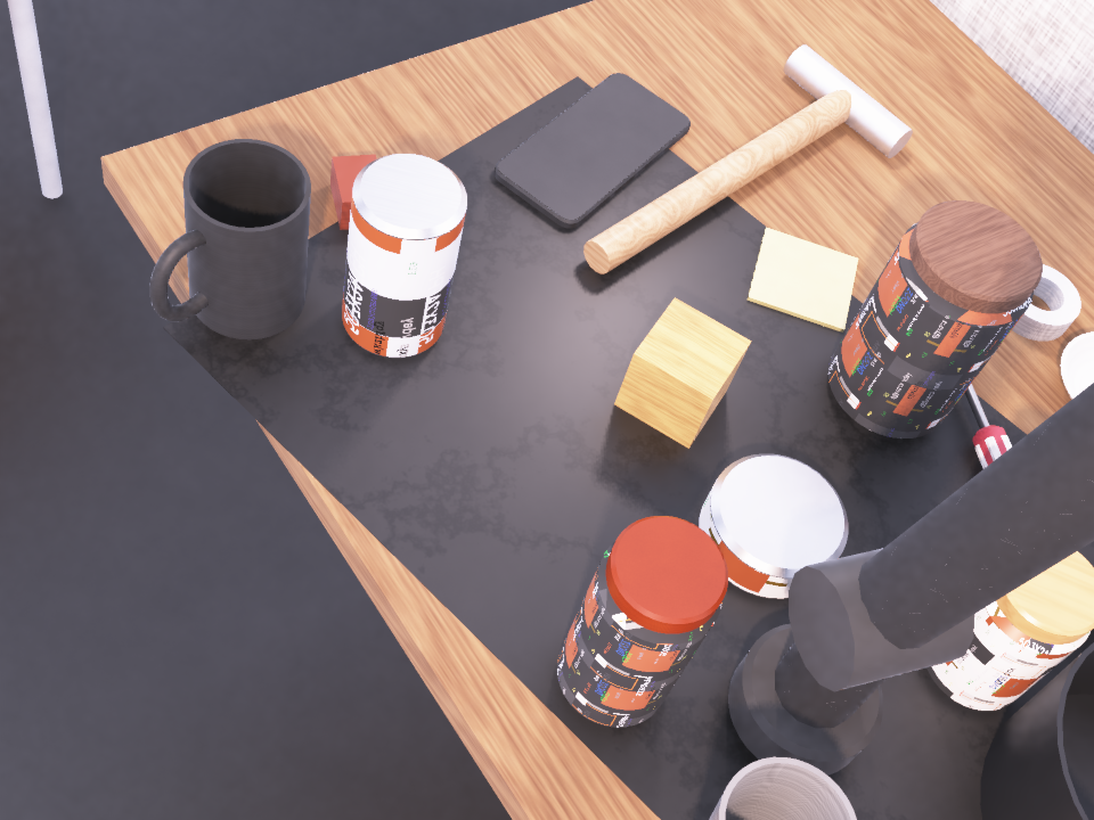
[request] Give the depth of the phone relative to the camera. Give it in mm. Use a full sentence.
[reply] The phone has a depth from the camera of 988 mm.
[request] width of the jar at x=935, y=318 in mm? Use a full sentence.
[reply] The width across the jar at x=935, y=318 works out to 82 mm.
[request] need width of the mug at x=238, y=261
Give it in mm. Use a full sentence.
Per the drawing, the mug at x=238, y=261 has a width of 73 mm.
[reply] Measured across, the mug at x=238, y=261 comes to 73 mm.
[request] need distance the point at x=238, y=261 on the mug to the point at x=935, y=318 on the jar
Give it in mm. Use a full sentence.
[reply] Between the point at x=238, y=261 on the mug and the point at x=935, y=318 on the jar, the distance is 405 mm.
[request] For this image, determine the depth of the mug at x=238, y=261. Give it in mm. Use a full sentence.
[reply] Along the camera's viewing axis, the mug at x=238, y=261 is 787 mm out.
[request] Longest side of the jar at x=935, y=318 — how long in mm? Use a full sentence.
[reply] The longest visible dimension of the jar at x=935, y=318 is 161 mm.
